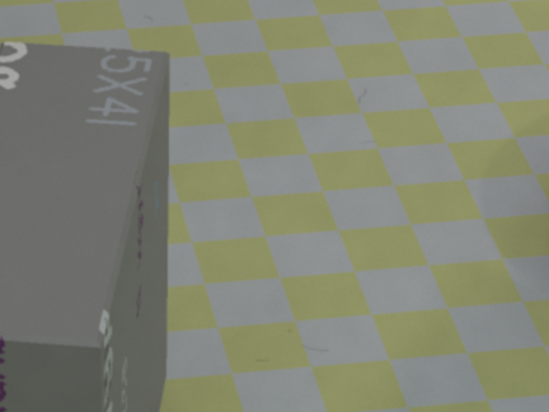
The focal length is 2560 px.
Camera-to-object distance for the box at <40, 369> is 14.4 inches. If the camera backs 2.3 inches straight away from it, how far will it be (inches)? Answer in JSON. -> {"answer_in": 16.7}
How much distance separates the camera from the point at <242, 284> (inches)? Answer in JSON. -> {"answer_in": 19.6}
